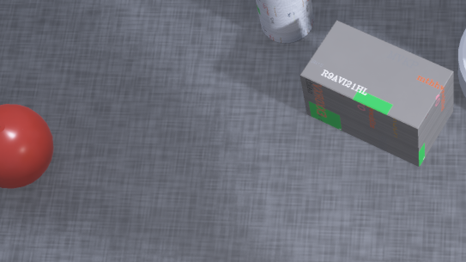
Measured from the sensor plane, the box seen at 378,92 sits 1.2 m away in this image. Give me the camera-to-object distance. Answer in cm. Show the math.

Depth = 120.0 cm (your figure)
No estimate is needed, so the answer is 120.0 cm.
